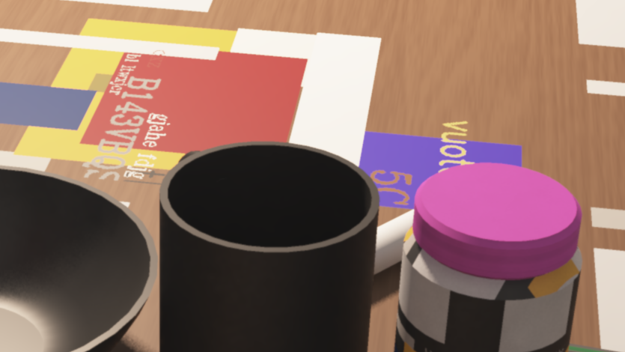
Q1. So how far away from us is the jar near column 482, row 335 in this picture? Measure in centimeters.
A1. 54.7

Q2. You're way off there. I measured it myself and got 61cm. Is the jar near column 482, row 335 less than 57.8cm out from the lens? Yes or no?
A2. No

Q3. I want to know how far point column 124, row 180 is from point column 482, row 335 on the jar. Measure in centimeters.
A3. 32.7

